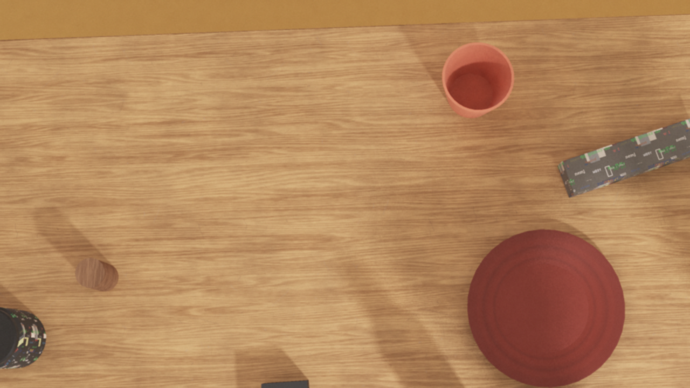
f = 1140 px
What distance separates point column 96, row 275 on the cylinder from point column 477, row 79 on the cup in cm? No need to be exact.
around 55 centimeters

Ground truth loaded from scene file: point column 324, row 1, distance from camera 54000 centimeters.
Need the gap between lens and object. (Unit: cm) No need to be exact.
That 54000 centimeters doesn't fit this picture. I'd estimate 227 centimeters.

